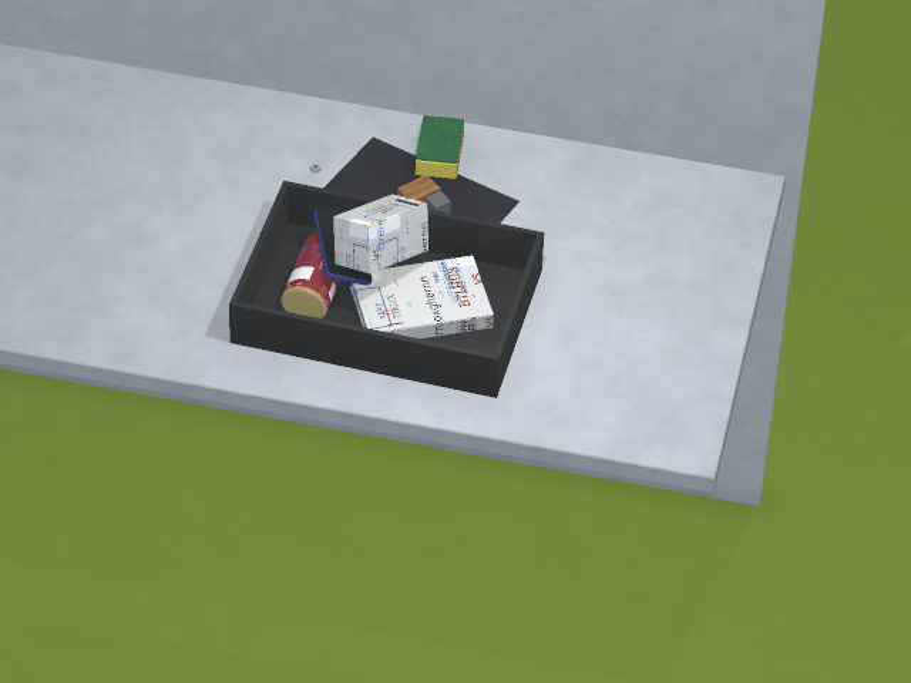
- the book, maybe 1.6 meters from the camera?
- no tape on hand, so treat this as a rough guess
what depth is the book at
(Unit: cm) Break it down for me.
True span ~ 18.0 cm
Endpoints: (358, 310), (485, 291)
Span in pixels = sqrt((485 - 358)**2 + (310 - 291)**2) = 128 px
Focal length ~ 3540 px
Depth = focal length * true span / span in pixels = 3540 * 18.0 / 128 = 497.8 cm
